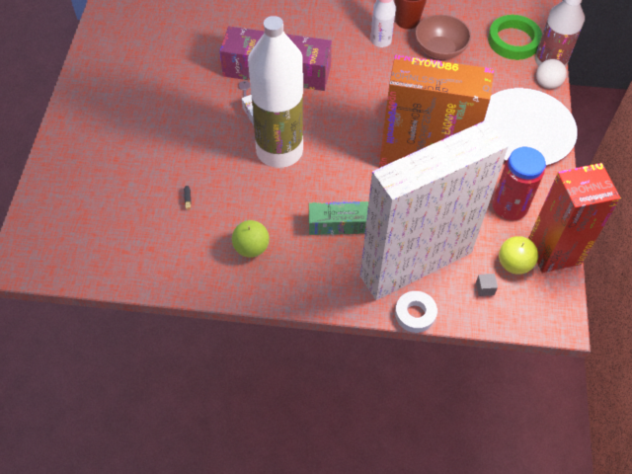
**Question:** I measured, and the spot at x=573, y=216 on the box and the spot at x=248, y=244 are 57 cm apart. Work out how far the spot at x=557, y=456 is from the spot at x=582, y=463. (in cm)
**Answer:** 7 cm

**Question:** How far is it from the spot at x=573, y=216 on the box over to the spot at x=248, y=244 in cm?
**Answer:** 57 cm

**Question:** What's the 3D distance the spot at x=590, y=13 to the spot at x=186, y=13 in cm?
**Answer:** 161 cm

